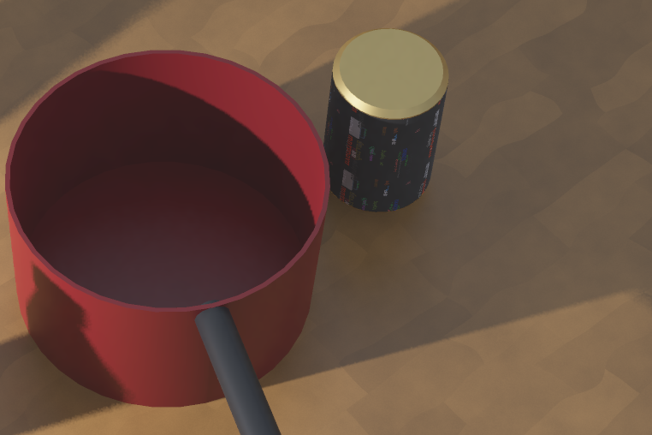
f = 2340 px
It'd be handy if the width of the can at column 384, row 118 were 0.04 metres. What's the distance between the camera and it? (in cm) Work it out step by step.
True size ≈ 7.2 cm
Endpoints: (327, 112), (439, 128)
Size in pixels = √((439 − 327)² + (128 − 112)²) = 113 px
Distance = focal length × true size / size in pixels = 2340 × 7.2 / 113 = 149.1 cm
